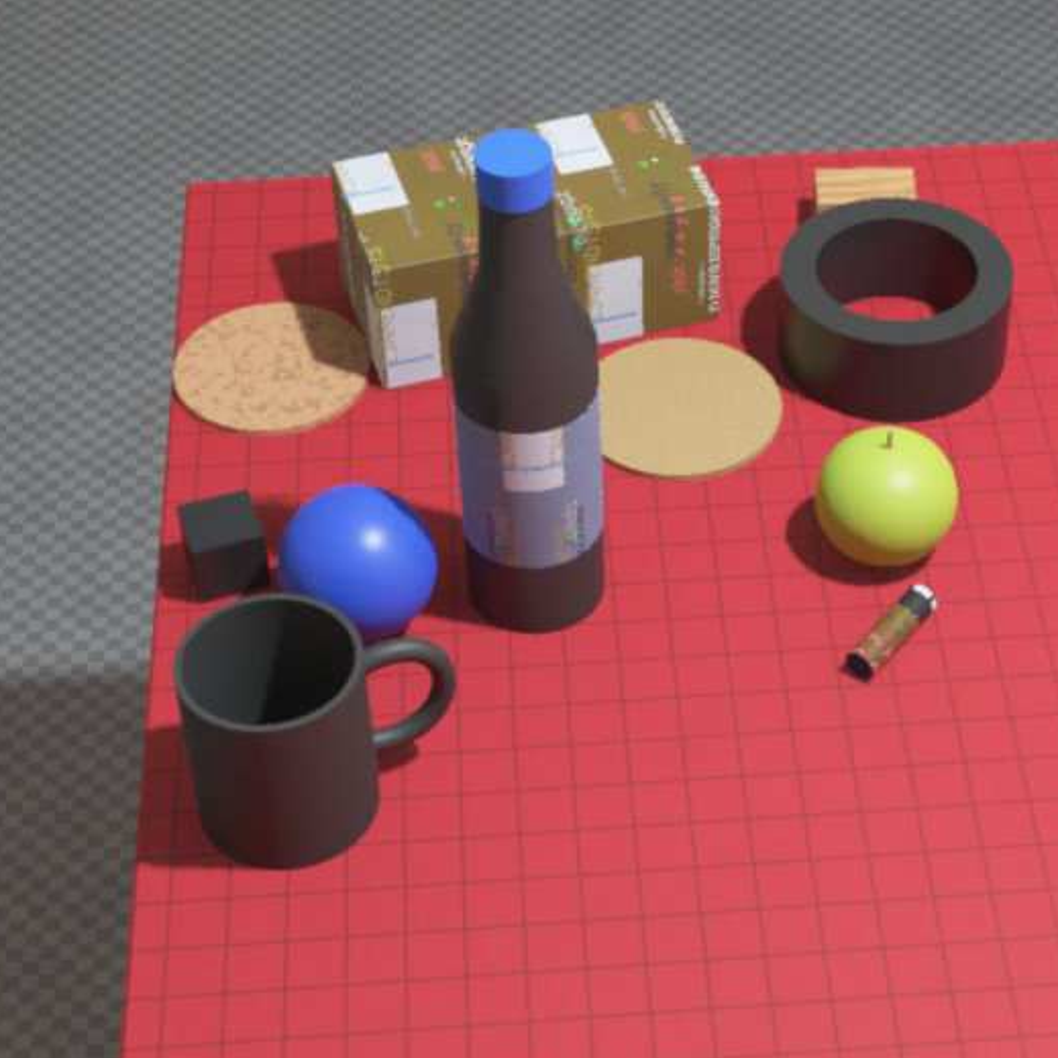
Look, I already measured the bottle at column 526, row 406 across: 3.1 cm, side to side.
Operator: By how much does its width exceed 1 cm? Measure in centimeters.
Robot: That comes to 2.1 cm.
